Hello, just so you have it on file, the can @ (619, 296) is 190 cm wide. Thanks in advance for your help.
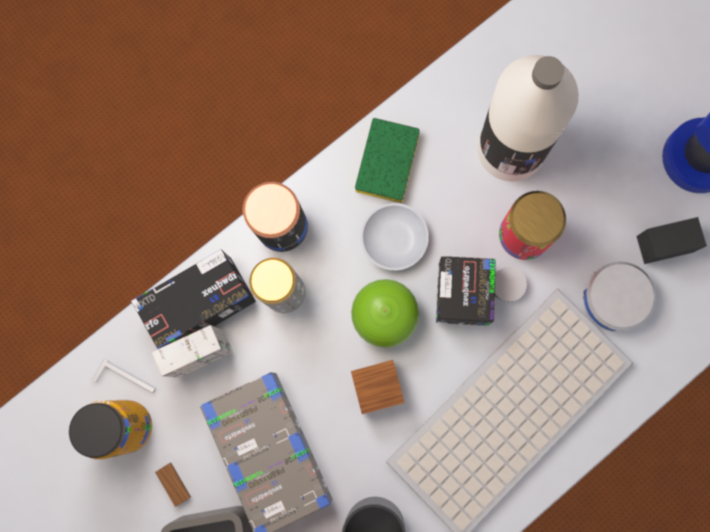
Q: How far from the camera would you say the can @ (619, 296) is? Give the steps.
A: 190 cm can't be right, so I'll go by the picture.
Real span: about 8.7 cm
Endpoints: (584, 305), (653, 288)
Span in pixels = sqrt((653 - 584)^2 + (305 - 288)^2) = 71 px
Focal length: about 990 px
Depth = focal length * real span / span in pixels = 990 * 8.7 / 71 = 121.3 cm
